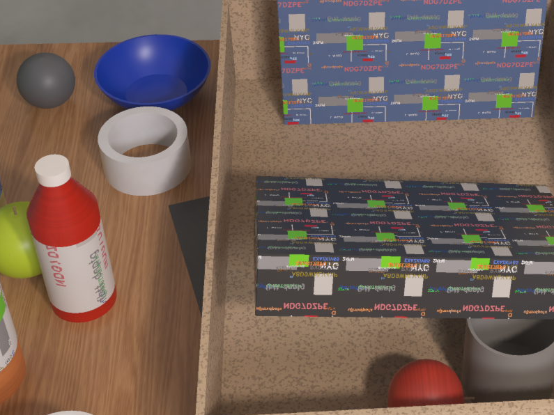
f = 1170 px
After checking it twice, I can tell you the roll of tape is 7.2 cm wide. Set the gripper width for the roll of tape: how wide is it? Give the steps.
True size = 7.2 cm (from the question)
No estimate is needed, so the answer is 7.2 cm.
